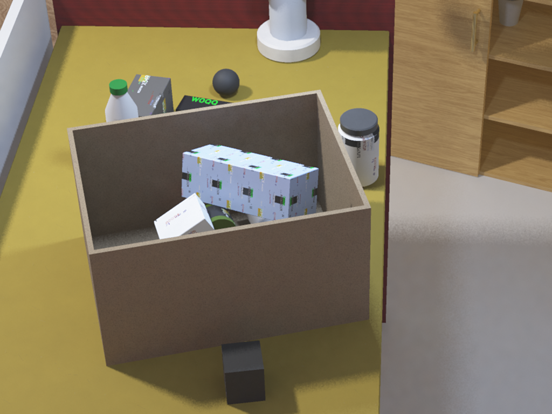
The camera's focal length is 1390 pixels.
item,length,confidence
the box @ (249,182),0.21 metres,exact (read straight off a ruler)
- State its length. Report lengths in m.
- 0.21 metres.
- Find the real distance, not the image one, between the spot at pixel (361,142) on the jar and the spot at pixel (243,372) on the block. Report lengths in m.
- 0.51 metres.
